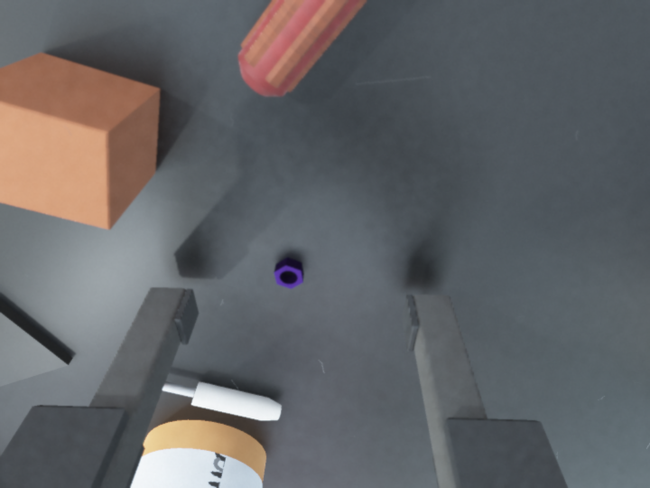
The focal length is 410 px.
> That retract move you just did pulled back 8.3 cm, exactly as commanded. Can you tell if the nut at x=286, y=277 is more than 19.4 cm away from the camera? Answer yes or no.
no
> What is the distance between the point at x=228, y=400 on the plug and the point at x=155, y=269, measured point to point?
7.5 cm
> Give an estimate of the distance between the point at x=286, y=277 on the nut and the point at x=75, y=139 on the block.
8.2 cm
